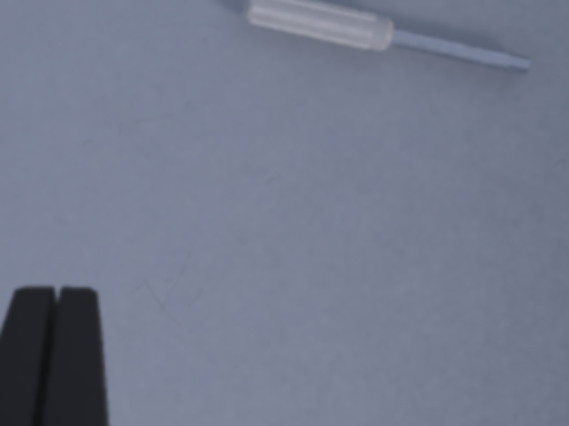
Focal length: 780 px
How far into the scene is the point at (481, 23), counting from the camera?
16.5 inches
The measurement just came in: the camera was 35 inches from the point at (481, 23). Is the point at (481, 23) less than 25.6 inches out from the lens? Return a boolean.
false
